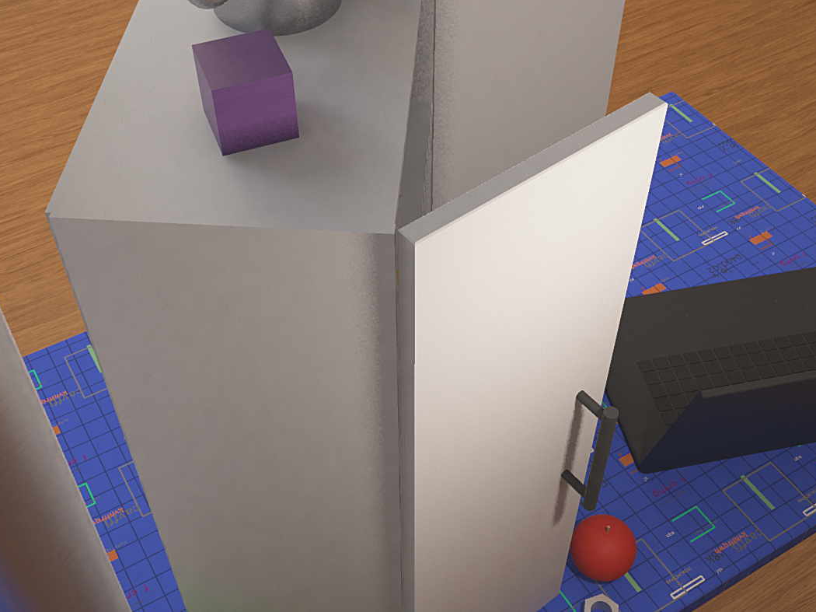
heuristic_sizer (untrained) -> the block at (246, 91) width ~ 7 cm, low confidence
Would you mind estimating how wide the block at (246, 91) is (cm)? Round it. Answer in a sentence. The width across the block at (246, 91) works out to 5 cm.
